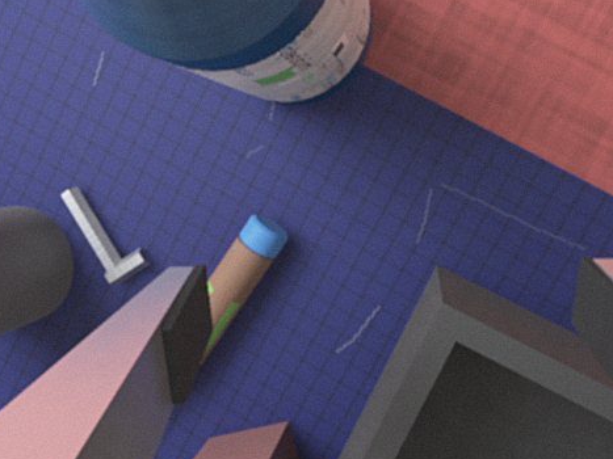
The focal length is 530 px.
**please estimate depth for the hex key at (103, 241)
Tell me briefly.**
Maybe 21.6 cm.

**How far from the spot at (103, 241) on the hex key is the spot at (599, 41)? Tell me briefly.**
Straight line: 20 cm.

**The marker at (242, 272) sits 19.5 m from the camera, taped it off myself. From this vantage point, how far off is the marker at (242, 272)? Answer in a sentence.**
About 19.5 cm, going by the photo. Is 19.5 m a typo?

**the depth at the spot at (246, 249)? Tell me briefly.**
About 19.3 cm.

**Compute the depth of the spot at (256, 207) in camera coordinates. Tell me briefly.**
20.7 cm from the camera.

